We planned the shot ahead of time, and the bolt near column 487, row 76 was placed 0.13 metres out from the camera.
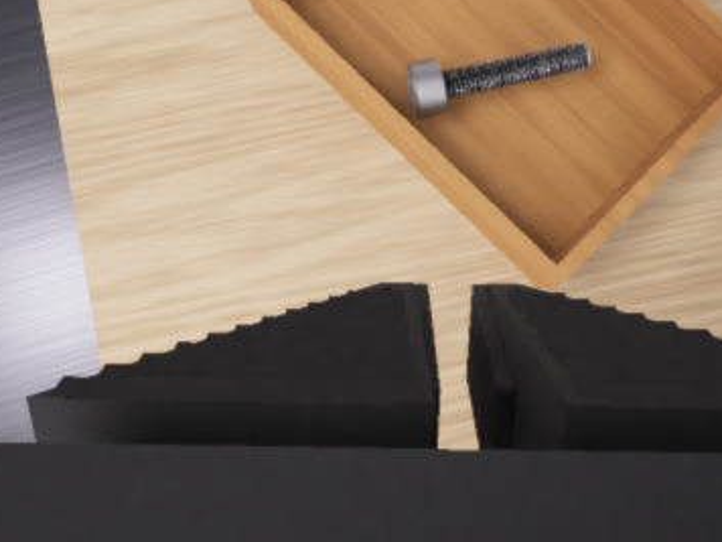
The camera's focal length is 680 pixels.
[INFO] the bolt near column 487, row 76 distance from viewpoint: 0.13 metres
